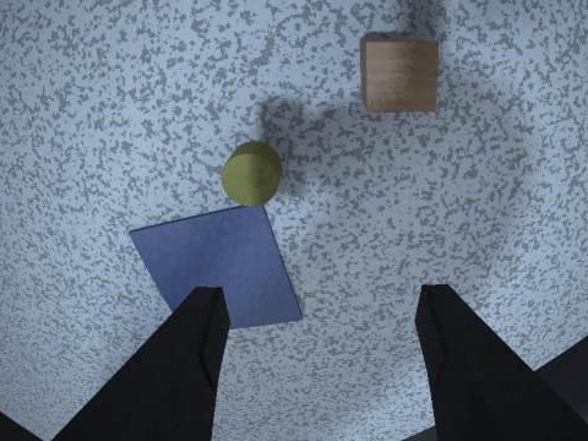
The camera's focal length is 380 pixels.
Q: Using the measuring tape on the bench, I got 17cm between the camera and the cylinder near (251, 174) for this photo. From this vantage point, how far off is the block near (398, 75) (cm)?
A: About 13.3 centimeters.
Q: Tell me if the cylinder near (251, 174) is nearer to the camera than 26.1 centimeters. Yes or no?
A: Yes.
